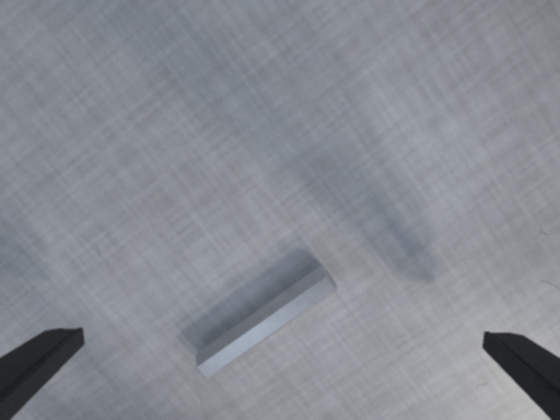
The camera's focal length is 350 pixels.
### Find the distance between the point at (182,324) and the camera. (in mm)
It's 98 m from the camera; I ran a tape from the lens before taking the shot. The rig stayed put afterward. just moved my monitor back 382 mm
I think there's been a mix-up: it looks like 98 mm, not 98 m.

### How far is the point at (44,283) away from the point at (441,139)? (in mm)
Approx. 113 mm.

